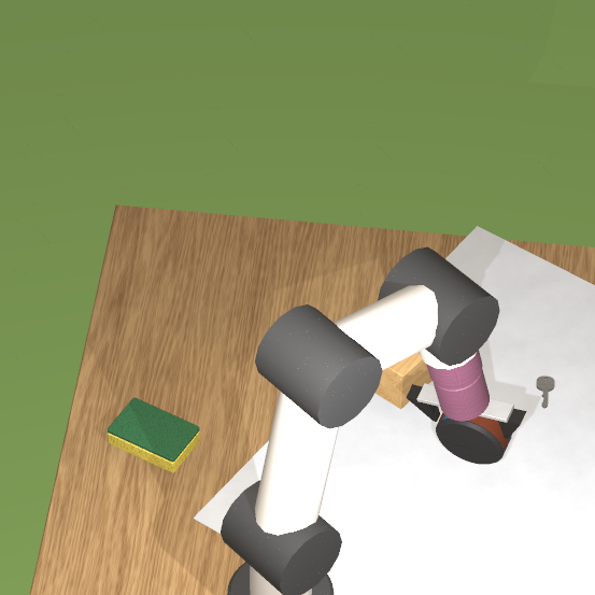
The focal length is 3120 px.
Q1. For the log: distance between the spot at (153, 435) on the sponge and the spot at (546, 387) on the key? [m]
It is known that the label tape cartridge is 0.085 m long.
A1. ~0.5 m

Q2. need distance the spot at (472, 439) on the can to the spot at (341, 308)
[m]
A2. ~0.3 m

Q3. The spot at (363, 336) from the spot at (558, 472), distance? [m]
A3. ~0.5 m

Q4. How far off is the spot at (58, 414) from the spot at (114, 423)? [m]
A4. ~1 m

